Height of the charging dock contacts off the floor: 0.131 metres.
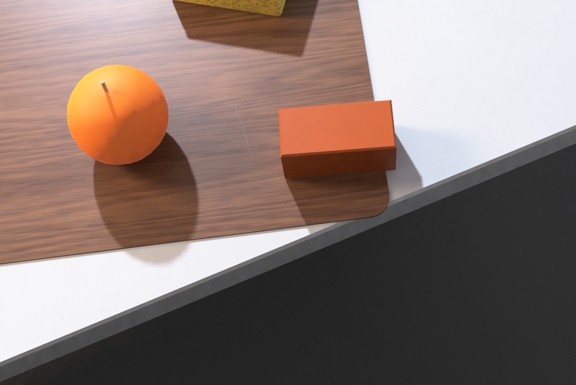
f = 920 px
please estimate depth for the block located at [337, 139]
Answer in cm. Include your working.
Actual size ≈ 7.5 cm
Endpoints: (280, 144), (394, 134)
Size in the image = √((394 - 280)² + (144 - 134)²) = 114 px
Distance from the camera = focal length · actual size / size in the image = 920 · 7.5 / 114 = 60.5 cm
